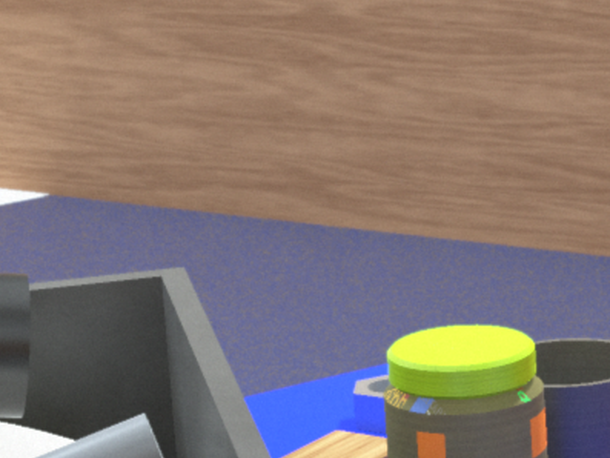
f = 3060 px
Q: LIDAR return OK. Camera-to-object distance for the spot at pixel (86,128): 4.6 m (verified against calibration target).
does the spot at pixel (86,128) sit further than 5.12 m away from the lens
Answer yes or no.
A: no
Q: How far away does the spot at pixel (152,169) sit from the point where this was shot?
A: 4.54 m
